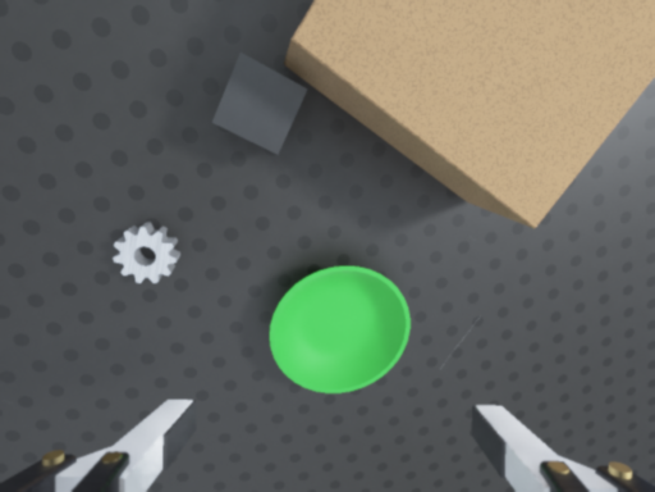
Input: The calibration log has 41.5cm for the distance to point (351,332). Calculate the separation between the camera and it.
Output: 41.5cm.
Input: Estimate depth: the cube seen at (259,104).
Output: 28.7cm.
